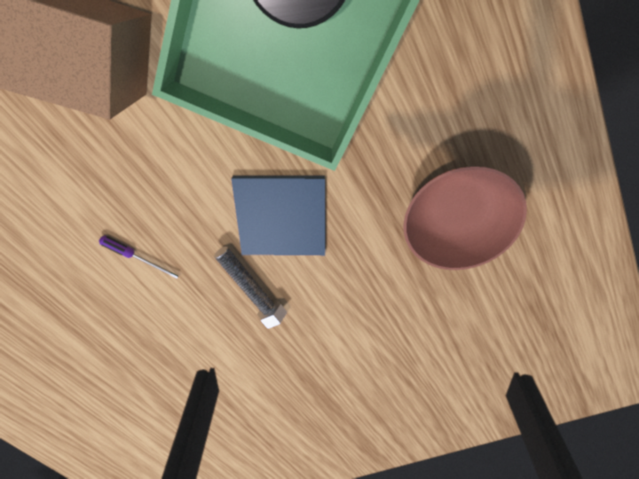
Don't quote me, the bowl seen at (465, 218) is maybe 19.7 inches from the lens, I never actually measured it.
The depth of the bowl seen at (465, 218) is 17.9 inches.
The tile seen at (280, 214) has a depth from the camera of 17.8 inches.
